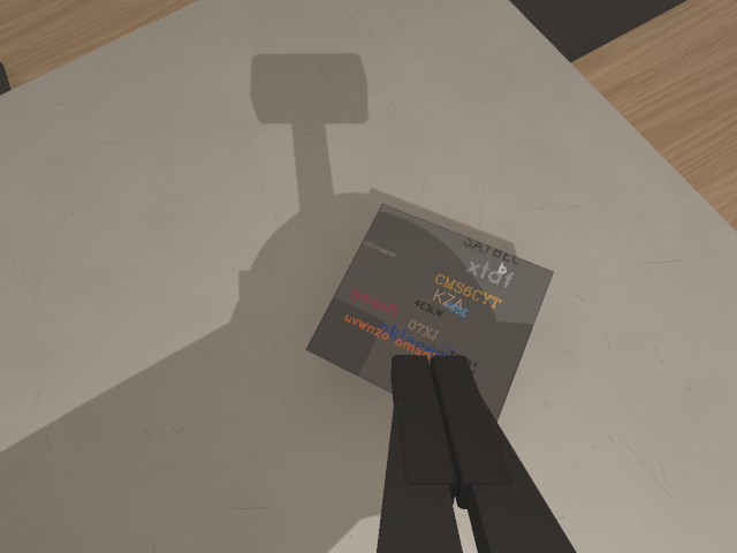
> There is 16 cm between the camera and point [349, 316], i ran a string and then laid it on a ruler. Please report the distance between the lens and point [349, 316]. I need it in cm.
16 cm.
